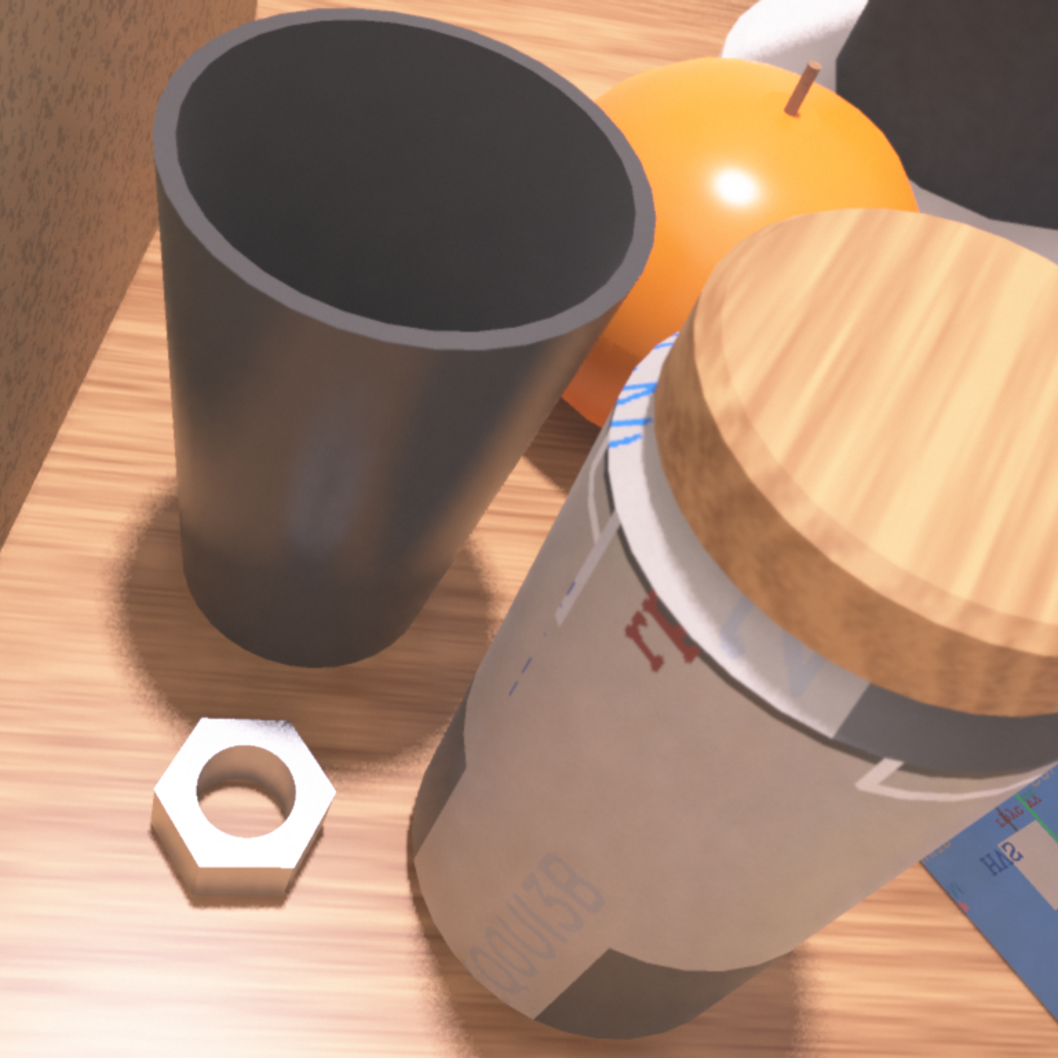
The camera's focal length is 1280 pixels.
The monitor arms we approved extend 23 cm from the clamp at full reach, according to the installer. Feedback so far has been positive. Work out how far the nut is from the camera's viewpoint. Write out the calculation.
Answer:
Real span ~ 2.9 cm
Endpoints: (152, 807), (328, 807)
Span in pixels = 328 - 152 = 176 px
Depth = focal length * real span / span in pixels = 1280 * 2.9 / 176 = 21.1 cm
